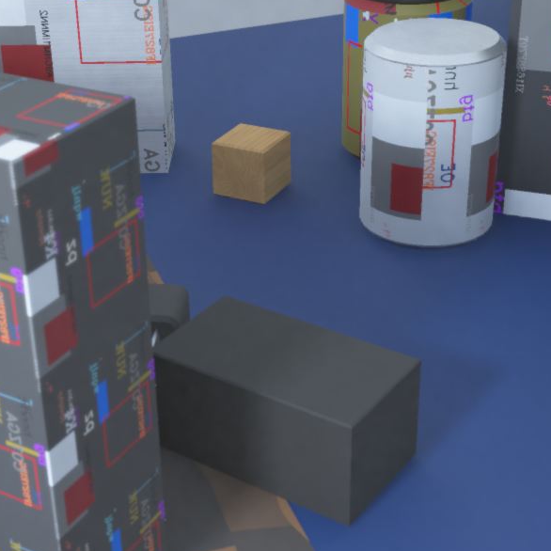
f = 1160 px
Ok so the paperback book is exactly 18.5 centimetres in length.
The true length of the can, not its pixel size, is 12.6 centimetres.
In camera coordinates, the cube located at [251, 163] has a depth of 68 centimetres.
